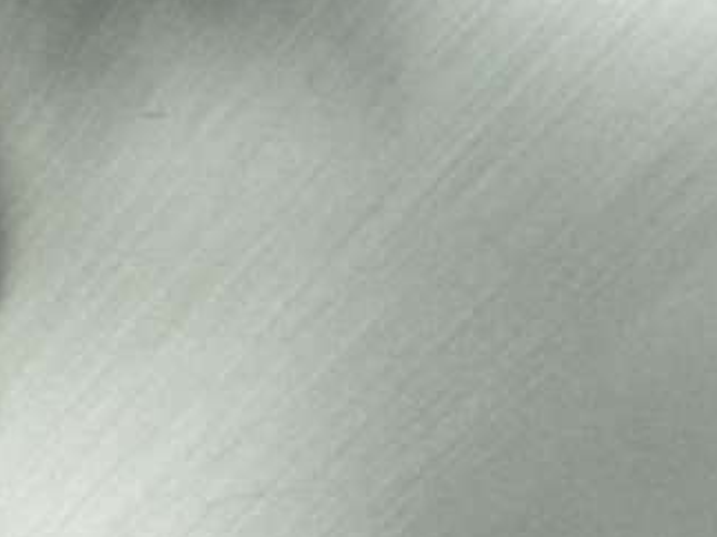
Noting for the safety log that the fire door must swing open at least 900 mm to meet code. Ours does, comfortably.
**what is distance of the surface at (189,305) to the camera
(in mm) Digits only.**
168

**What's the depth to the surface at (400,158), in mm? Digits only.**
162

